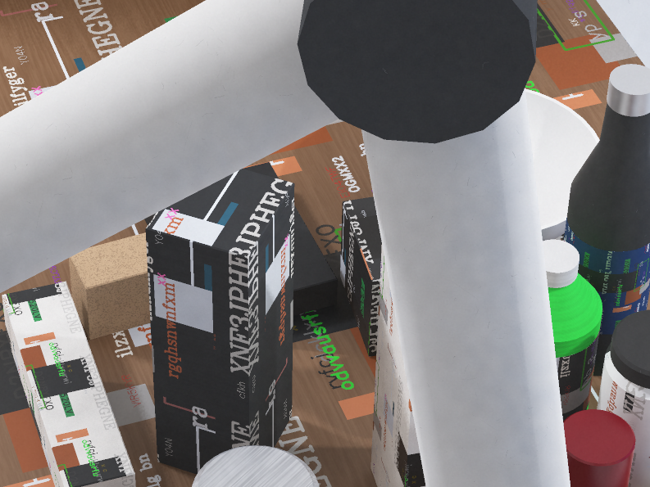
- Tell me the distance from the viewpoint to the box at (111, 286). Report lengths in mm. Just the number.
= 1474
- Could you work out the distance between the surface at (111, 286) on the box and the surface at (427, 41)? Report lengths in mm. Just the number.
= 771
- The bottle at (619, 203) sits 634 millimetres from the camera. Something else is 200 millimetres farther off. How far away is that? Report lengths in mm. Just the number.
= 834
